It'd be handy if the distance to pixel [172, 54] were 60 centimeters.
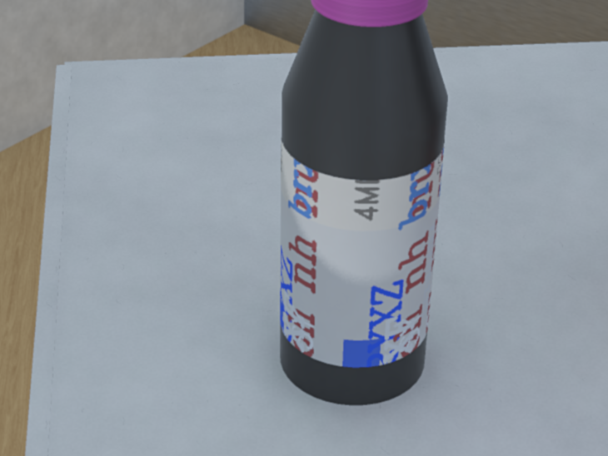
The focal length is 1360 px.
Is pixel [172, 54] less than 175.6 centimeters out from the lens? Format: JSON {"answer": false}
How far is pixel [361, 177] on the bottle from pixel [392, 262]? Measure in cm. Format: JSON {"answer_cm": 3}
